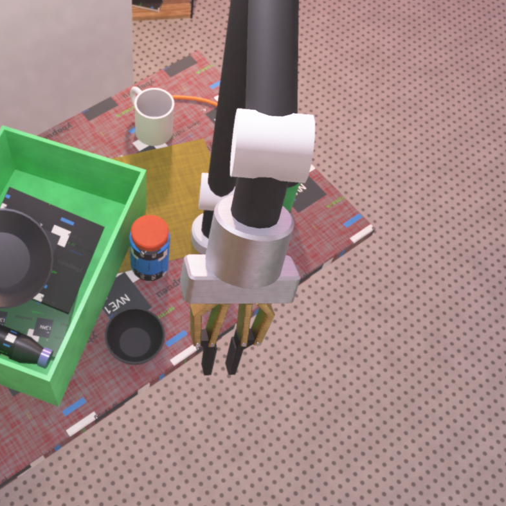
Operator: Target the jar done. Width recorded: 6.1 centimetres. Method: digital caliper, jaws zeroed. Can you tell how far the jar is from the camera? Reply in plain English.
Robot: The depth is 109.2 centimetres.
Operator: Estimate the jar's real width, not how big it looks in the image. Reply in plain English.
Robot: 6.1 centimetres wide.
